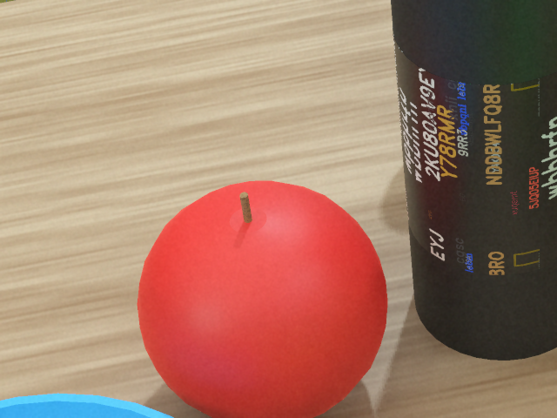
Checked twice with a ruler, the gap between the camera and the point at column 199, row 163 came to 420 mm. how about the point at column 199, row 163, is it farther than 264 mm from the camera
Yes.

